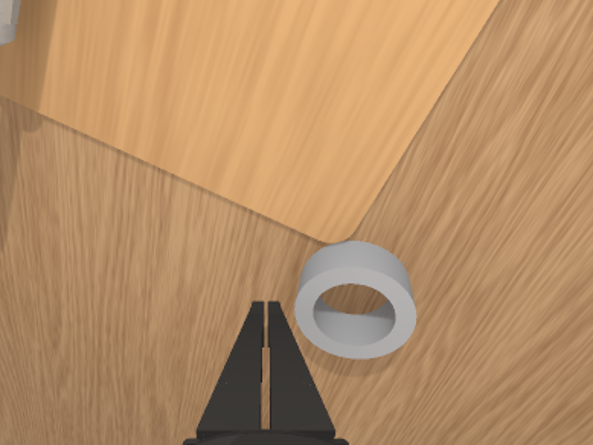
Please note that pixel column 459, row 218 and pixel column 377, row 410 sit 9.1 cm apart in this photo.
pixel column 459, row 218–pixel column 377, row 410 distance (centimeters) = 9.1
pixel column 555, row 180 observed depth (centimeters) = 10.5
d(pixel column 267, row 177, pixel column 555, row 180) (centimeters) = 7.7
